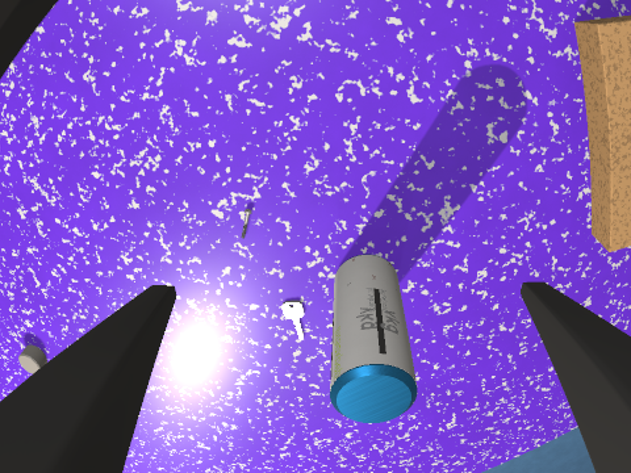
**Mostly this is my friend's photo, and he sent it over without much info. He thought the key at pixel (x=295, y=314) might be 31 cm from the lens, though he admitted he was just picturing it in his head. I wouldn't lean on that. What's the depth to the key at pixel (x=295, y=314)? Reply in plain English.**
I'd say 38.3 cm.

